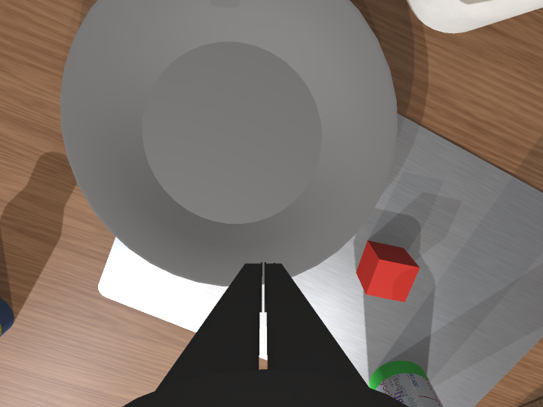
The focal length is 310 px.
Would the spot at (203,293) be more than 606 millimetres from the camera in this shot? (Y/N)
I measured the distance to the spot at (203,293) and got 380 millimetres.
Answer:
N
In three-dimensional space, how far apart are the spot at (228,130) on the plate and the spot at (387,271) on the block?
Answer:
~213 millimetres
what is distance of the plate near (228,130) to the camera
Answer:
~310 millimetres
